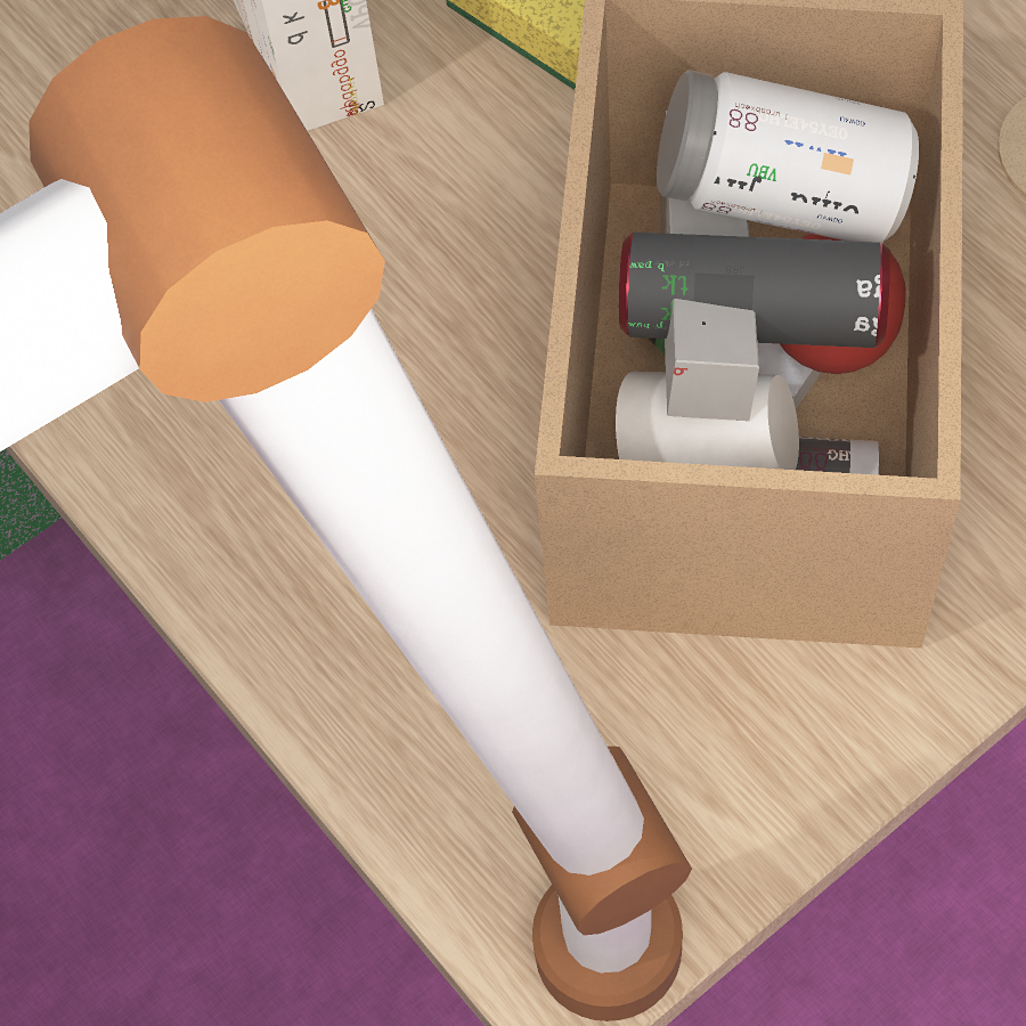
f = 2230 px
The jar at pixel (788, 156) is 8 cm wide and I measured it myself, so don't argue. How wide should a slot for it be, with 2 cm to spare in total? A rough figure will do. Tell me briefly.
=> Going by the figure you gave, it's 10 cm.
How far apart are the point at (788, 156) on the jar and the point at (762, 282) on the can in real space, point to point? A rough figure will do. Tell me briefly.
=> It comes to 7 cm.
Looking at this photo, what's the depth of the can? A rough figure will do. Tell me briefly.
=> That's 127 cm.
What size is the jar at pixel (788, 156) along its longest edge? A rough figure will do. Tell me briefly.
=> It's 15 cm long.
